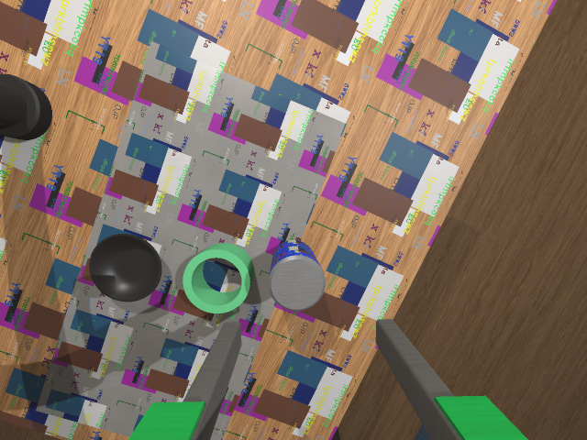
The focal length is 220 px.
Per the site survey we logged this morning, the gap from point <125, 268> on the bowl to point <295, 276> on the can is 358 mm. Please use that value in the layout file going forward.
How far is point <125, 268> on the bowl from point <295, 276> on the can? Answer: 358 mm
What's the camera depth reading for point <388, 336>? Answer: 169 mm
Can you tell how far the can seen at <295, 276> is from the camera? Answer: 331 mm
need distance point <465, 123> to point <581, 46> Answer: 2183 mm
